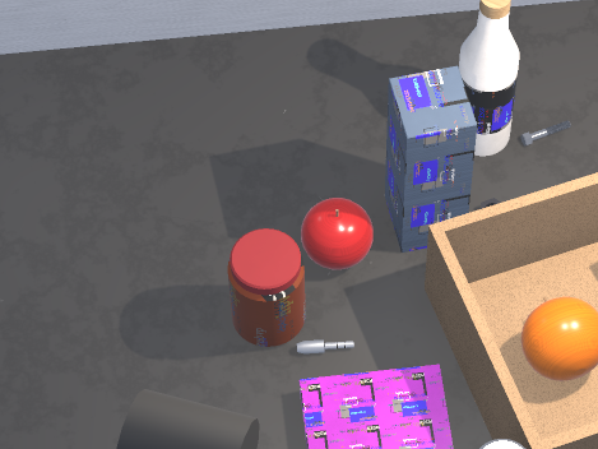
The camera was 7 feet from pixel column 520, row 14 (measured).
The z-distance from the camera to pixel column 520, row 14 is 7 feet.
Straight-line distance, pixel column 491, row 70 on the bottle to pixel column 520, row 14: 0.7 feet.
